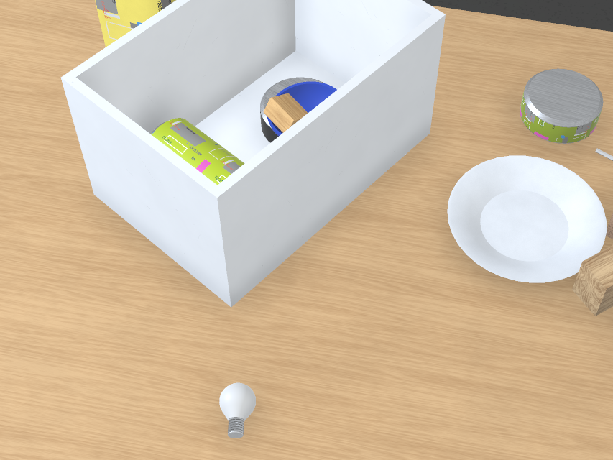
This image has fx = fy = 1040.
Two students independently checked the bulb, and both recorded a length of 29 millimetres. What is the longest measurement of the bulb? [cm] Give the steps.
Actual span ≈ 2.9 cm (as stated)
So the length is 2.9 cm.
